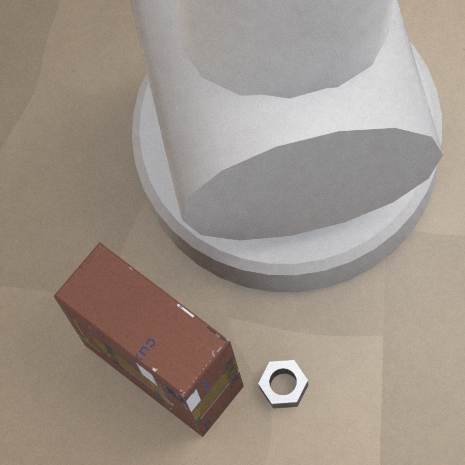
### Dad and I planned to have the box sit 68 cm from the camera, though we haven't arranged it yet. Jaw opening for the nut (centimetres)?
about 2.2 cm

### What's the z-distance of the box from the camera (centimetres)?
about 66.7 cm

